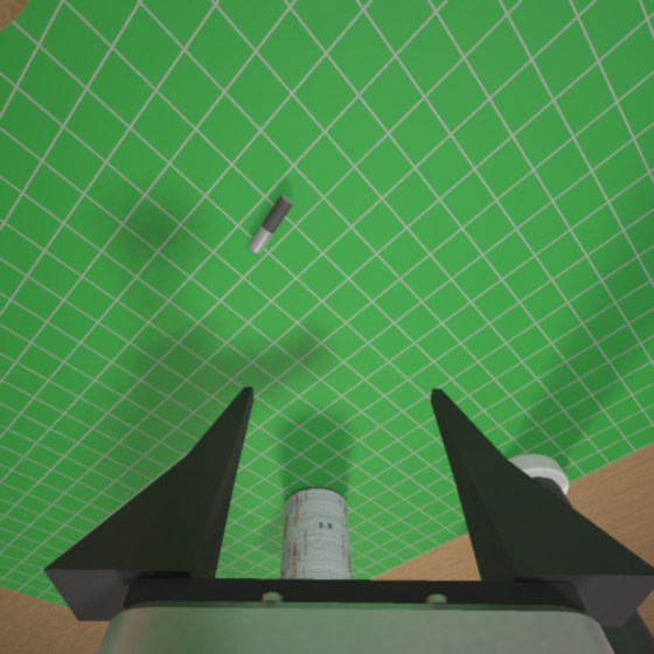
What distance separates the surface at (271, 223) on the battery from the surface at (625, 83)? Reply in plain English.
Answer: Around 24 cm.
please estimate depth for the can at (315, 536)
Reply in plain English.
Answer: The camera is 38.5 cm from the can at (315, 536).
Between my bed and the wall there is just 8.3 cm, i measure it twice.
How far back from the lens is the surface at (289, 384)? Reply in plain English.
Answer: About 35.6 cm.
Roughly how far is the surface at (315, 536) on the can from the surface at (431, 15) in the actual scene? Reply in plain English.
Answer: About 43.2 cm apart.
